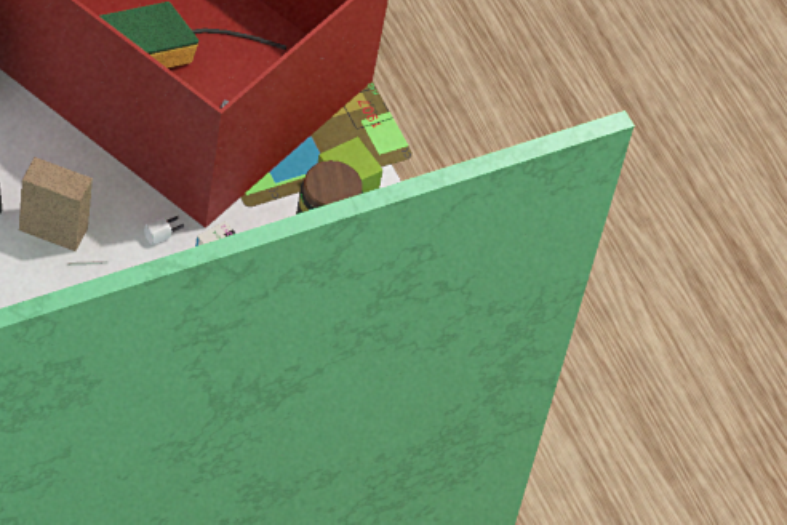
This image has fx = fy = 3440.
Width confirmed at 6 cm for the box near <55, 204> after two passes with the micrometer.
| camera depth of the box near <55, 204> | 284 cm |
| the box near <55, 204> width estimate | 6 cm |
